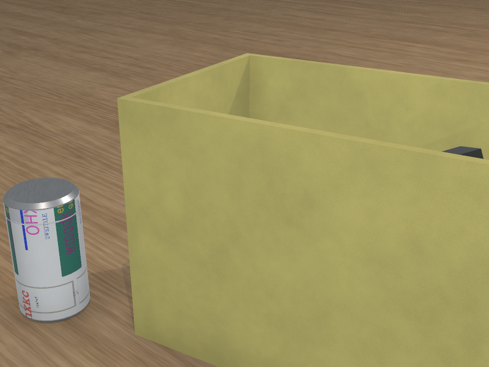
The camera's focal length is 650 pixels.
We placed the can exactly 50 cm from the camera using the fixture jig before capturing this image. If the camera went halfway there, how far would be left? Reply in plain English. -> That comes to 25 cm.
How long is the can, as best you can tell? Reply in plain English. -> 11.5 cm end to end.
